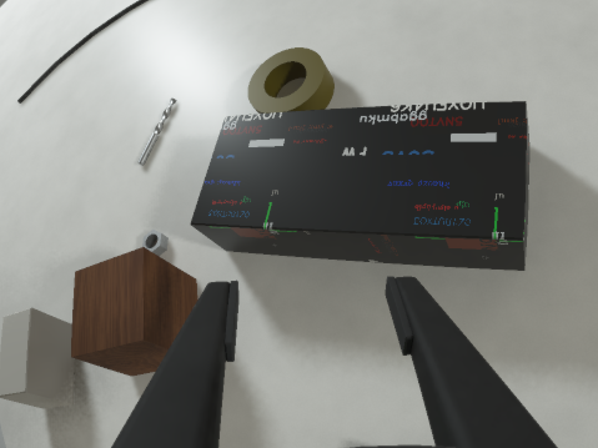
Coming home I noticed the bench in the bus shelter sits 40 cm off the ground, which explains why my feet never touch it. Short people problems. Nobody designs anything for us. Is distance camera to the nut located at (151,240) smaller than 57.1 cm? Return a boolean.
true
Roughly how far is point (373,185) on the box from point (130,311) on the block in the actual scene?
~14.5 cm
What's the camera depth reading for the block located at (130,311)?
~27.3 cm
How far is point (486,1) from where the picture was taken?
~33.2 cm
